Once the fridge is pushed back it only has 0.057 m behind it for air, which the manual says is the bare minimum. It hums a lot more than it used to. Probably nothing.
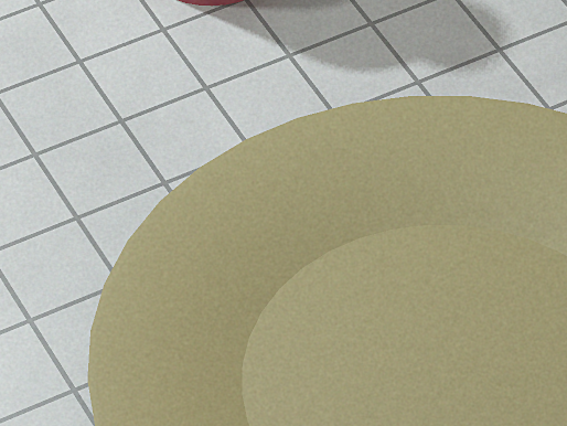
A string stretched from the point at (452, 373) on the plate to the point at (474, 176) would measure 0.09 m.
